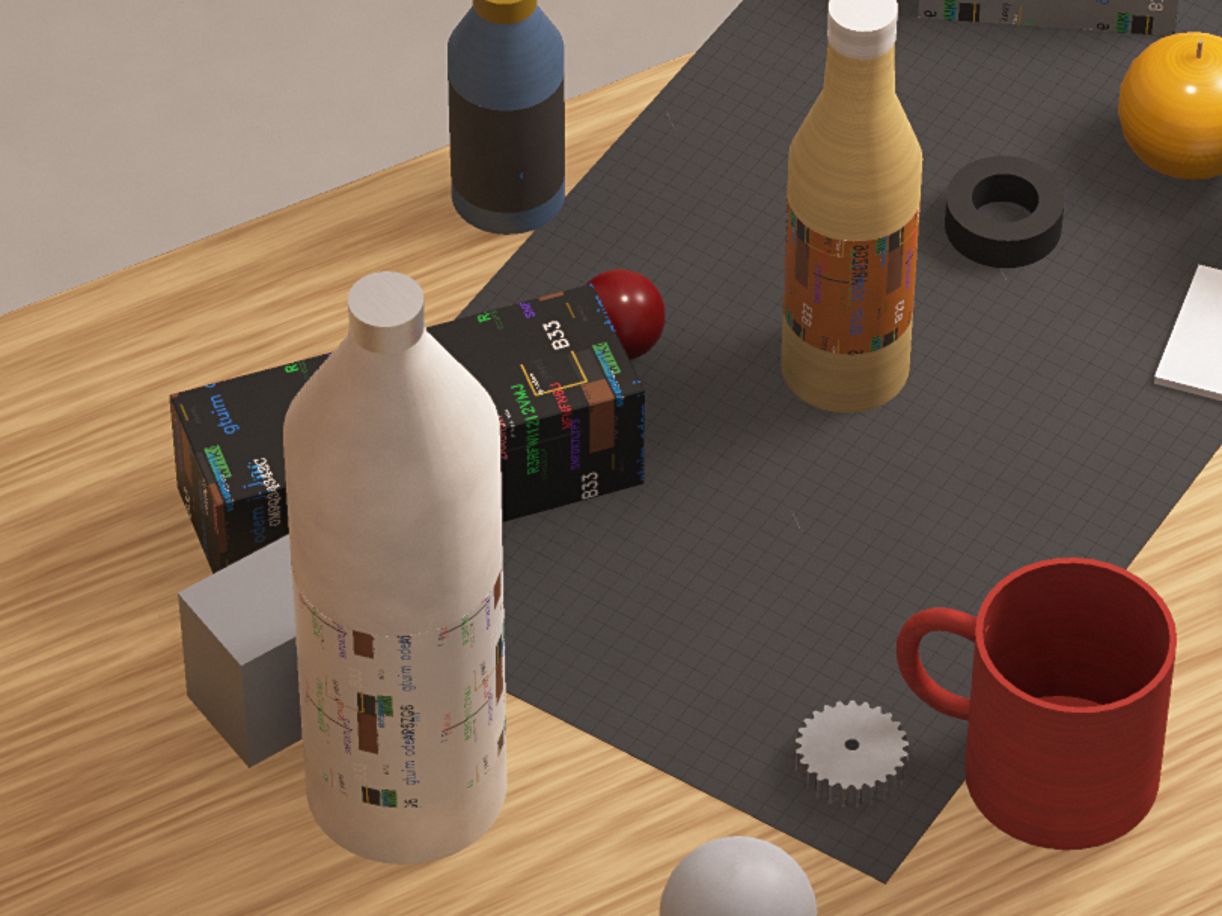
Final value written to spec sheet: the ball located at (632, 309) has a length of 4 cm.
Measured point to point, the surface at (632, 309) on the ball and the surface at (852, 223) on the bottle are 14 cm apart.
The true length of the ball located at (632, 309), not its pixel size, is 4 cm.
